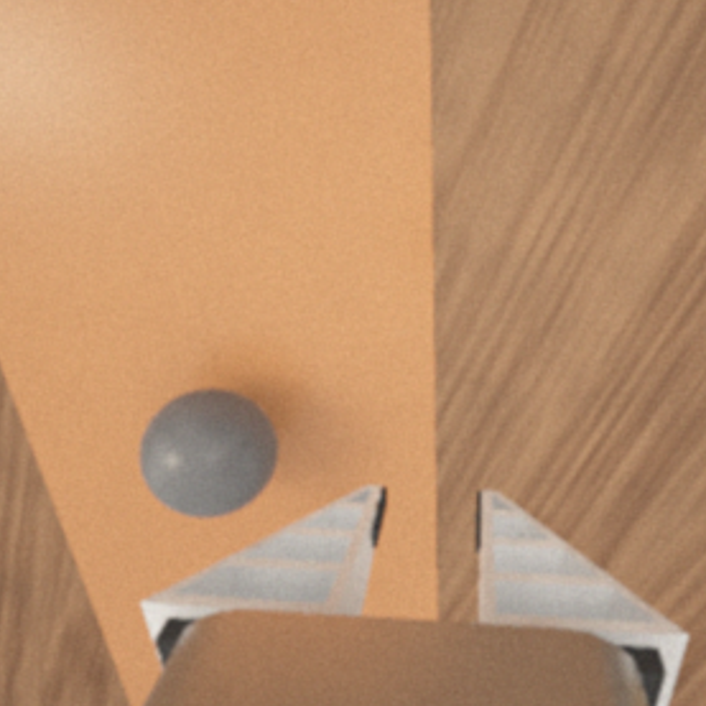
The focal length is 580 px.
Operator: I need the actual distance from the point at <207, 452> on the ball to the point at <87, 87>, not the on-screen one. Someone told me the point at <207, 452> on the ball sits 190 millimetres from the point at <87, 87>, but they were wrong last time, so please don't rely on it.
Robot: Just about 143 millimetres.
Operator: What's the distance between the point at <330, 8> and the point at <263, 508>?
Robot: It comes to 227 millimetres.
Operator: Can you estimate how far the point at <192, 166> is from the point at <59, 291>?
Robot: Approximately 86 millimetres.
